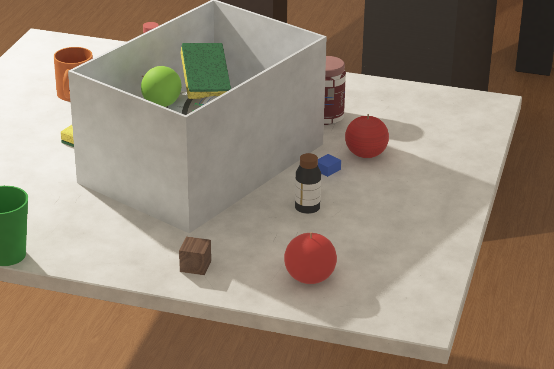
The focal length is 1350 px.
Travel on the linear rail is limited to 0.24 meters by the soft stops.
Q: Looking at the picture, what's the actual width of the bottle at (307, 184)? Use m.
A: 0.04 meters.
